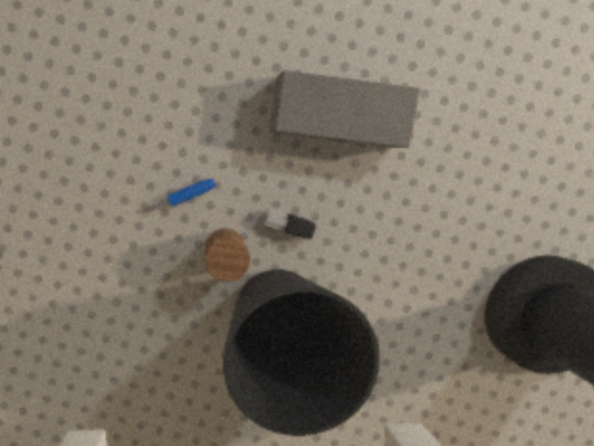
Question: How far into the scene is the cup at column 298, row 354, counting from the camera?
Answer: Roughly 40.7 centimeters.

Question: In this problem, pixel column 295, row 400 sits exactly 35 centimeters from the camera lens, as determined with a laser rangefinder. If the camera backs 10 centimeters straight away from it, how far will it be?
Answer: 45 centimeters.

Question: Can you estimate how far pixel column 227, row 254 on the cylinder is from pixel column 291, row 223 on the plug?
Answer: Roughly 5.7 centimeters.

